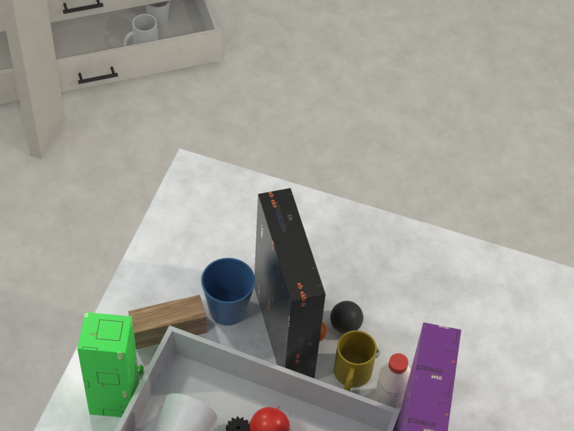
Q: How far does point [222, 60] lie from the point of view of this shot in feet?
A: 11.7 ft from the camera.
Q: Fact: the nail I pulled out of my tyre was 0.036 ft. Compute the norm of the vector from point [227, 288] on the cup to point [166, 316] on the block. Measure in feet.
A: About 0.4 ft apart.
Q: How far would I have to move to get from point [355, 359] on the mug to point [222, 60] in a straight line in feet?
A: Roughly 5.4 ft in a straight line.
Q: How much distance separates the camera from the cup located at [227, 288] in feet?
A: It's 7 ft away.
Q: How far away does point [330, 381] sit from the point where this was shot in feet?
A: Looks like 6.8 ft.
